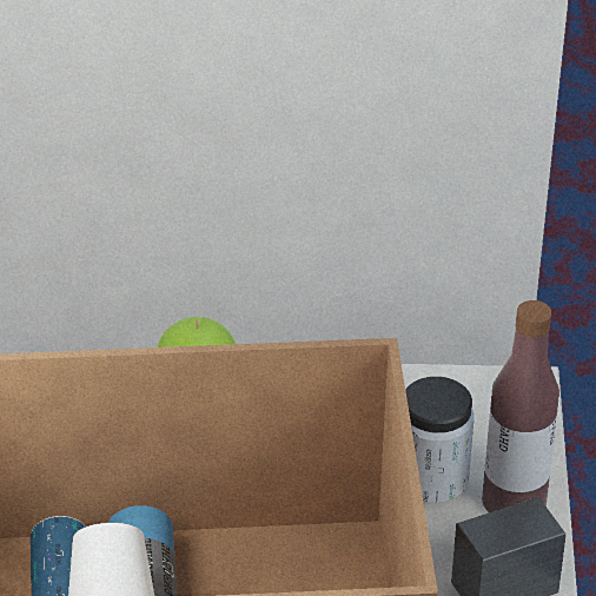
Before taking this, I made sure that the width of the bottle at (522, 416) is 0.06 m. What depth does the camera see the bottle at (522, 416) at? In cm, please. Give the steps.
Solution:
Real size ≈ 6.0 cm (given)
Edge pixels: (490, 404), (556, 410)
Size in the image = √((556 - 490)² + (410 - 404)²) = 66 px
Focal length ≈ 2720 px
Depth = focal length · real size / size in the image = 2720 · 6.0 / 66 = 247.3 cm
